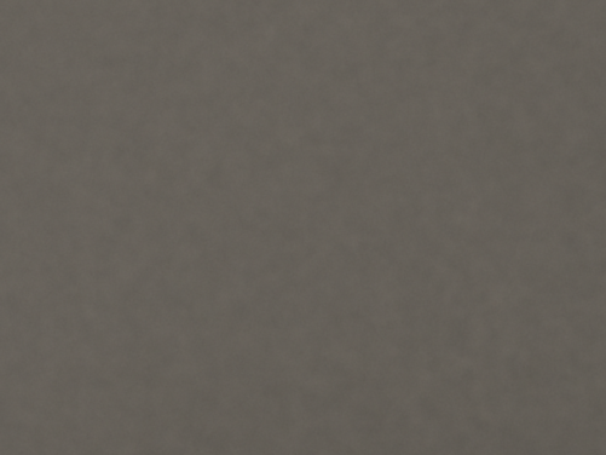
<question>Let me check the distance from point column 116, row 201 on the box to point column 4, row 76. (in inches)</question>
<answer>1.1</answer>
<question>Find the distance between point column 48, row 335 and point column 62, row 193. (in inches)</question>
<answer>0.8</answer>
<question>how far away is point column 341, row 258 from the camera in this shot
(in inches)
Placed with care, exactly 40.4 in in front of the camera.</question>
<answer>40.4</answer>
